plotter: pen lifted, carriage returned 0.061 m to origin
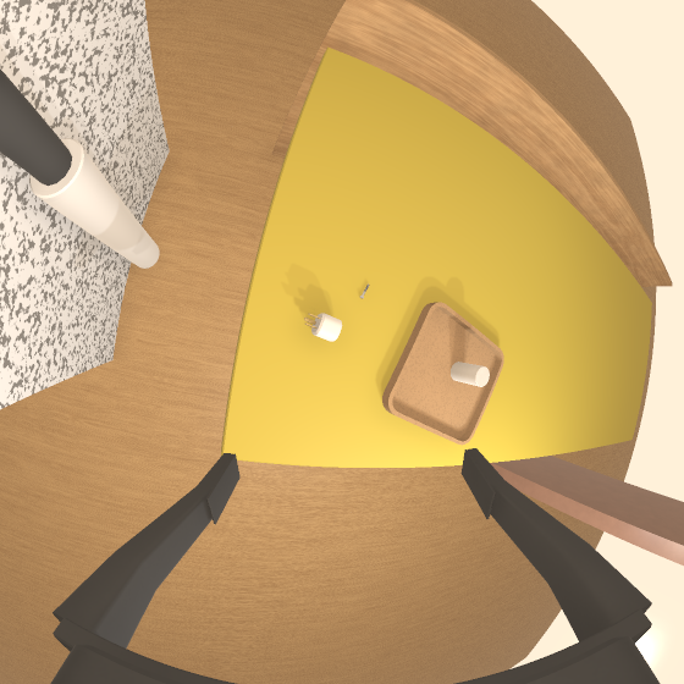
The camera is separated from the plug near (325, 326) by 0.387 m.
